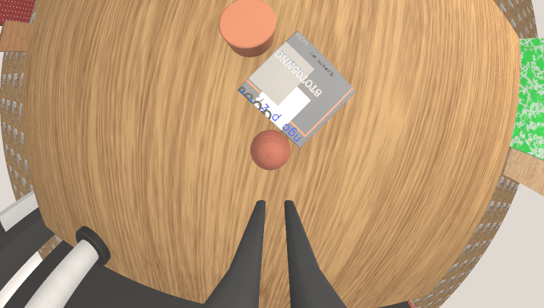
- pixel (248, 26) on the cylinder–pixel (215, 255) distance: 289 millimetres.
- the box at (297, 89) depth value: 170 millimetres.
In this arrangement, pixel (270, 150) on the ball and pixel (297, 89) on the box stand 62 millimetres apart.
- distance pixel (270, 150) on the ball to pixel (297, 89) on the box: 62 millimetres.
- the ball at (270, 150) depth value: 184 millimetres.
